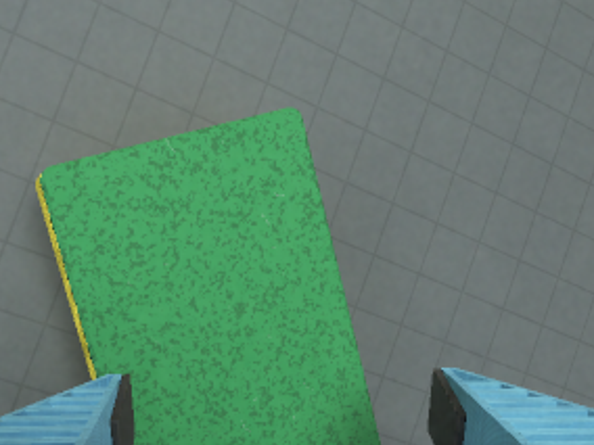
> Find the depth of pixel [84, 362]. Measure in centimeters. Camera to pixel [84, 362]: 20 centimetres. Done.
20 centimetres
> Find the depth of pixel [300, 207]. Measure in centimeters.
18.8 centimetres
